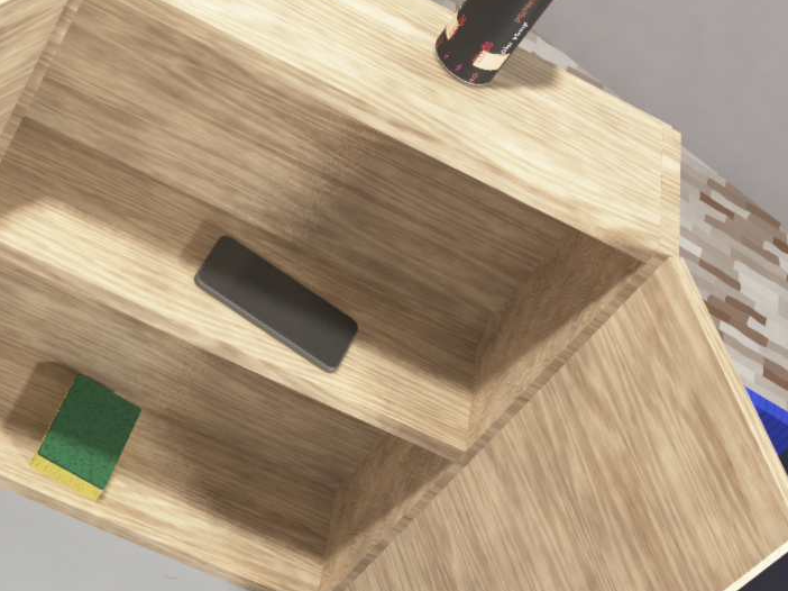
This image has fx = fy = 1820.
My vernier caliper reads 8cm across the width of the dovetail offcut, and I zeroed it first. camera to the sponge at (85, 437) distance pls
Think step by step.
True size ~ 7.3 cm
Edges: (53, 420), (120, 454)
Size in the image = sqrt((120 - 53)**2 + (454 - 420)**2) = 75 px
Depth = focal length * true size / size in the image = 1820 * 7.3 / 75 = 177.1 cm
